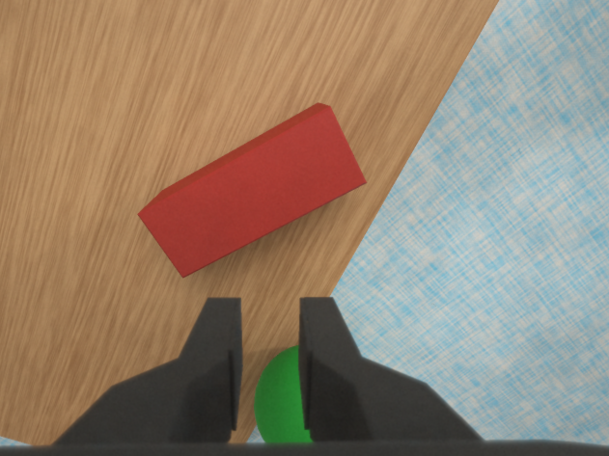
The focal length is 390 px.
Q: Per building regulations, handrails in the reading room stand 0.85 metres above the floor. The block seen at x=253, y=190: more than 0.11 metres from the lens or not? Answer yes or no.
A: yes
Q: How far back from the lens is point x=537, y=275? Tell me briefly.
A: Somewhere near 0.23 metres.
